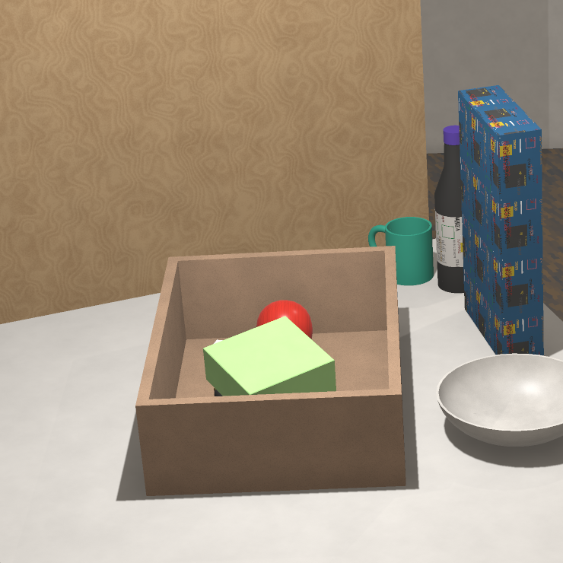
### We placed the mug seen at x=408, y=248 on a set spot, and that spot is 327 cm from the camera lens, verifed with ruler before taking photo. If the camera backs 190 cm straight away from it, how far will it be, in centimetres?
It works out to 517 cm.

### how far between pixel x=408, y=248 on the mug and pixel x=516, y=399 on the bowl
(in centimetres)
Straight line: 48 cm.

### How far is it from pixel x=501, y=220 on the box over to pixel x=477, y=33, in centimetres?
I get 398 cm.

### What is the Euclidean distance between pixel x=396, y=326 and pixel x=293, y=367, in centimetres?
Straight line: 19 cm.

